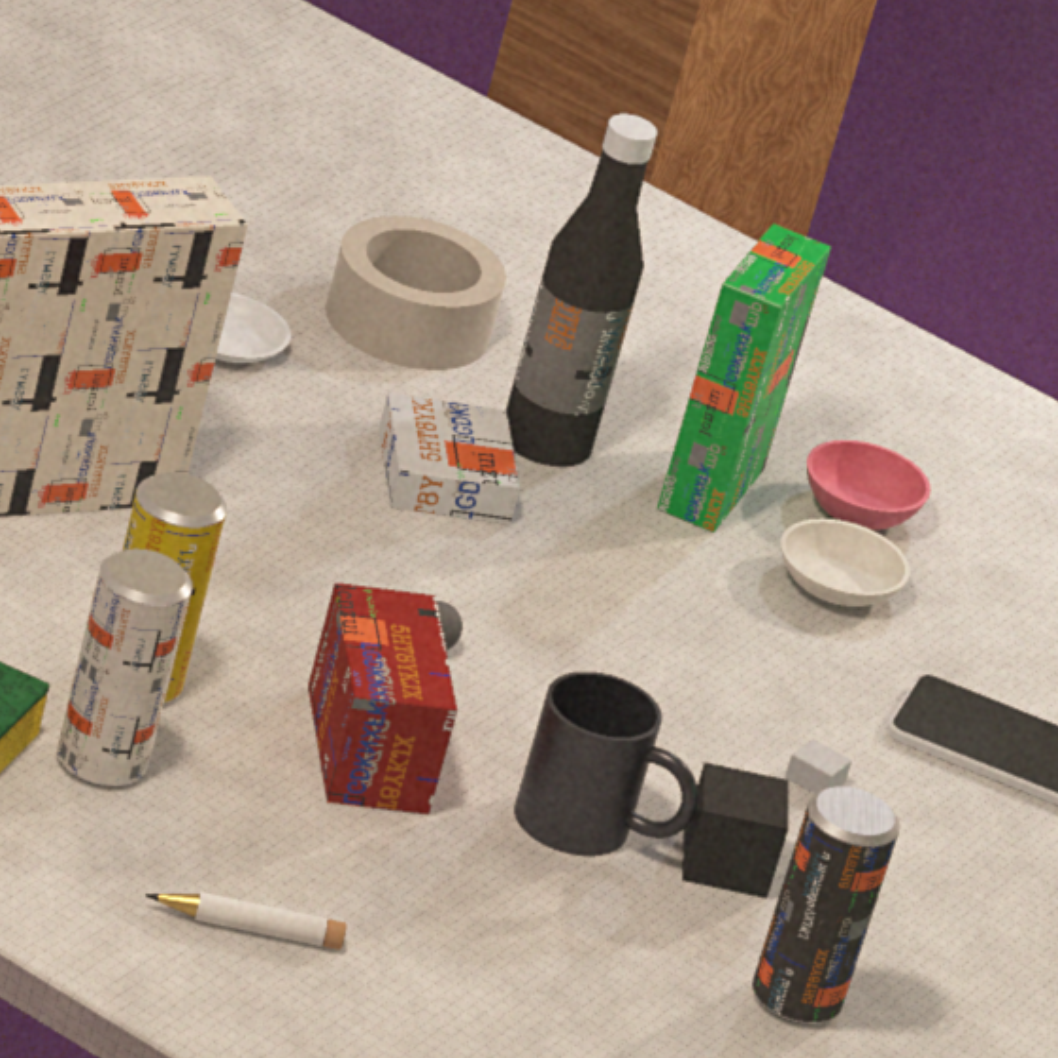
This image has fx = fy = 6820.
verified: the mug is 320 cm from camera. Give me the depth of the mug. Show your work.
Depth = 320.0 cm, as given
No estimate is needed, so the answer is 320.0 cm.
